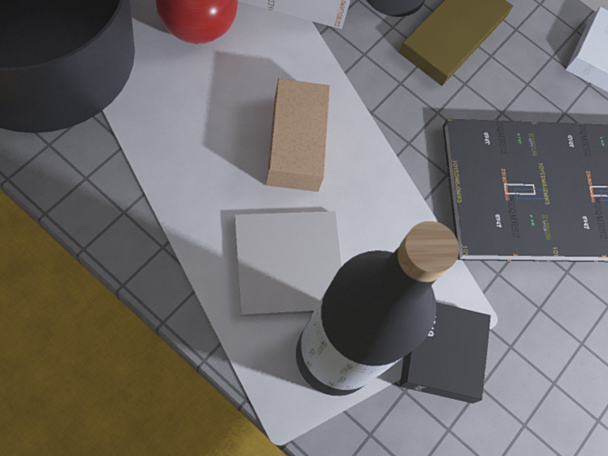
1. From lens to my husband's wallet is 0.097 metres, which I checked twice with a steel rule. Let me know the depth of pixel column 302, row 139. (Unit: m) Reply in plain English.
Estimated at 0.71 metres.
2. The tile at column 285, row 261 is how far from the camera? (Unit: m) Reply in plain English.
Close to 0.694 metres.
